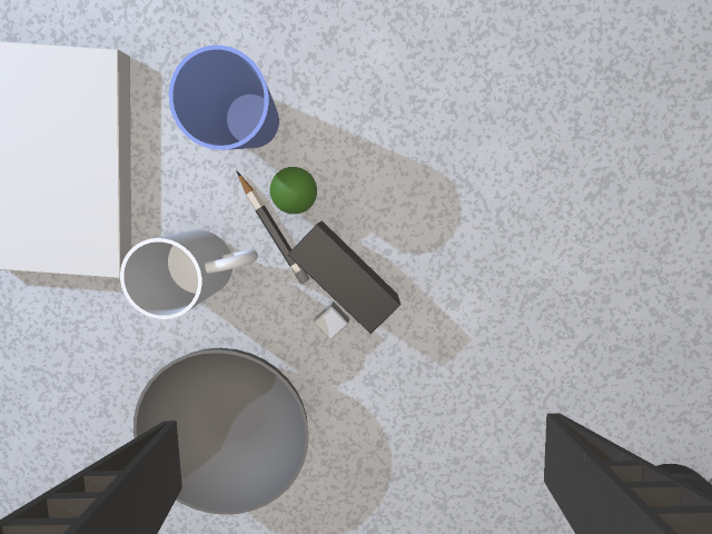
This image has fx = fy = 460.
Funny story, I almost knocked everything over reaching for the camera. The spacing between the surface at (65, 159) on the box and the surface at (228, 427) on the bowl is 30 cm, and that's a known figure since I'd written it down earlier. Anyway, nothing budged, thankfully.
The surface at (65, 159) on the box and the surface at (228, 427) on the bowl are 30 cm apart.
